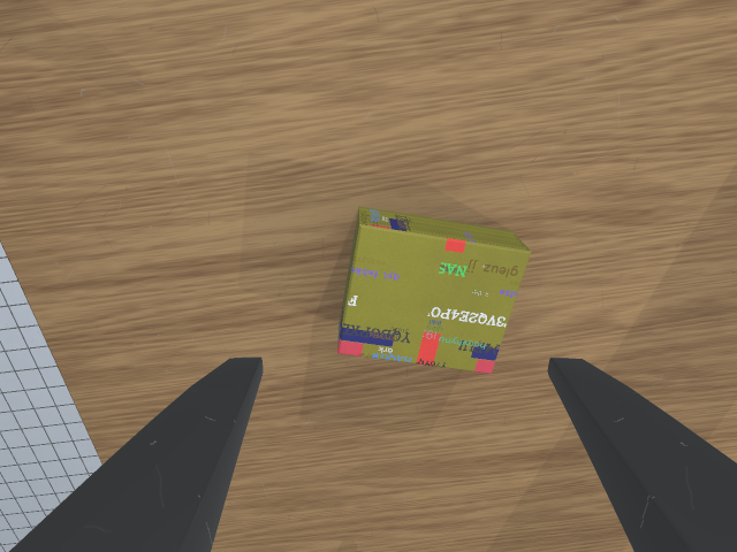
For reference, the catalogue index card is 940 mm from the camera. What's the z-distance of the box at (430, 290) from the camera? Approx. 179 mm.
